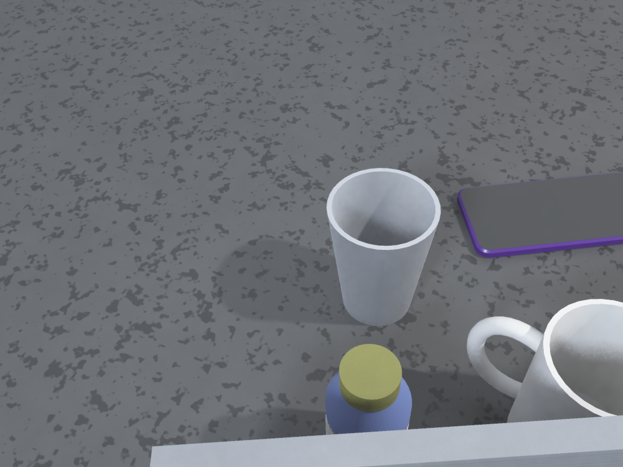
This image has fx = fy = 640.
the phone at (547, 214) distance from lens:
19.2 inches
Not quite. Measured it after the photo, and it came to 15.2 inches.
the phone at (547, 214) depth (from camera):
15.2 inches
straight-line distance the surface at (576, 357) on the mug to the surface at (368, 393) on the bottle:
4.5 inches
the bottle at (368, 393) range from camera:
9.4 inches
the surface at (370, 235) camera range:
13.7 inches
